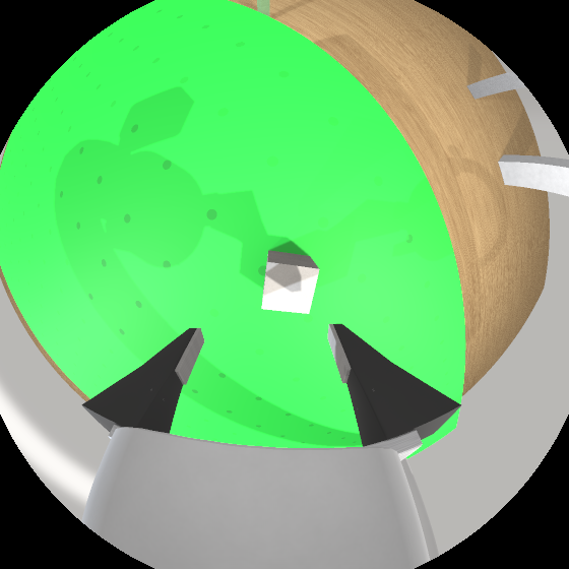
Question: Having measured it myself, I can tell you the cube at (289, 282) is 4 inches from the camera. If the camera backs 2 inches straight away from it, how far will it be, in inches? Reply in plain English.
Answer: It works out to 6 inches.

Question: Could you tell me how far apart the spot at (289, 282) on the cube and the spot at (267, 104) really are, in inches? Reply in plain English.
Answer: I get 4 inches.

